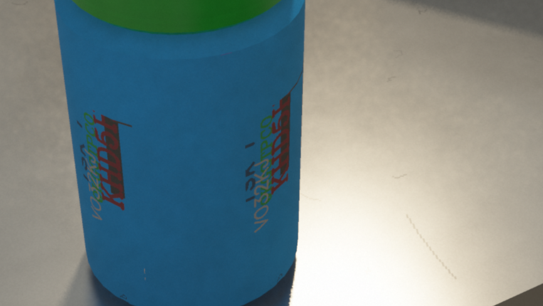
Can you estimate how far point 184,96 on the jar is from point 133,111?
Just about 0.7 inches.
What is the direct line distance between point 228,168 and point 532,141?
~6.8 inches
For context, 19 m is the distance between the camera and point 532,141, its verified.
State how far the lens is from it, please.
About 19 inches, going by the photo. Is 19 m a typo?
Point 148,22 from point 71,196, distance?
Approximately 5.7 inches.
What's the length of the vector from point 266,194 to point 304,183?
I'd say 3.4 inches.
